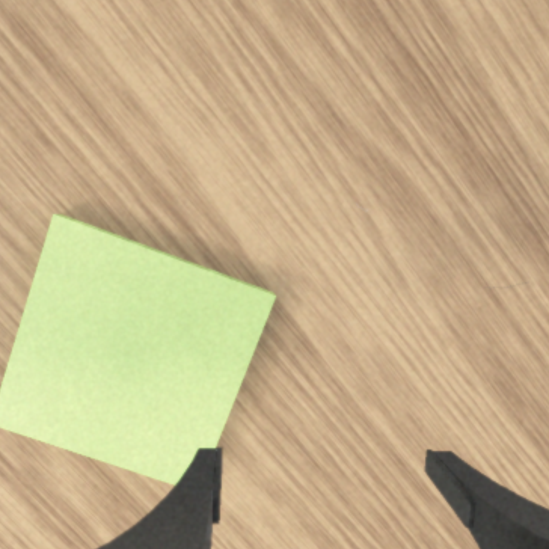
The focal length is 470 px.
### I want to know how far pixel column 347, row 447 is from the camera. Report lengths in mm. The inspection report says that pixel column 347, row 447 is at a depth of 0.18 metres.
180

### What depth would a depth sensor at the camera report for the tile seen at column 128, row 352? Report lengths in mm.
158

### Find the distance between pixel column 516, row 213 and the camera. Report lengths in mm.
175

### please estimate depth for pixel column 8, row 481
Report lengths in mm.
166

